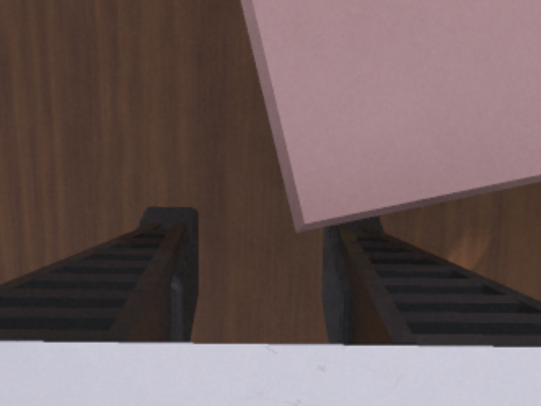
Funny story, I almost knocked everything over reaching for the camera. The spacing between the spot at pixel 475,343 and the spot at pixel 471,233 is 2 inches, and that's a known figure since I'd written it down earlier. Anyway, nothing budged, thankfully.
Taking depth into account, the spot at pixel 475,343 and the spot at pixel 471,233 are 2 inches apart.
